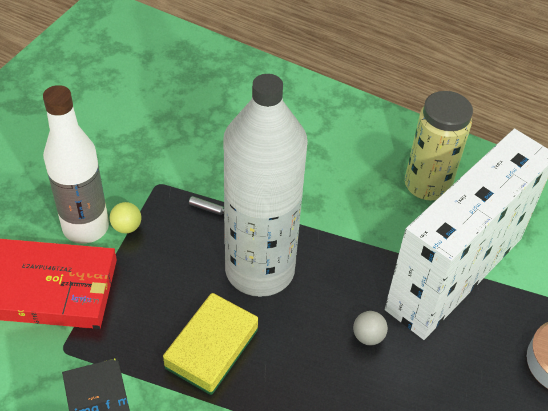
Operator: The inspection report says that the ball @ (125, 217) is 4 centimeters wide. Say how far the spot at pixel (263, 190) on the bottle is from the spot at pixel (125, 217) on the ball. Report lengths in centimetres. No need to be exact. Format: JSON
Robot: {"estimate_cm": 26}
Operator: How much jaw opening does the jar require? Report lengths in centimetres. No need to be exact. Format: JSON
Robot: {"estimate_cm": 7}
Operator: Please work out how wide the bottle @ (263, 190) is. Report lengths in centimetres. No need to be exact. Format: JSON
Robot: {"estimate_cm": 9}
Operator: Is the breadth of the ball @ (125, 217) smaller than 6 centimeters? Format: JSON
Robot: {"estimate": true}
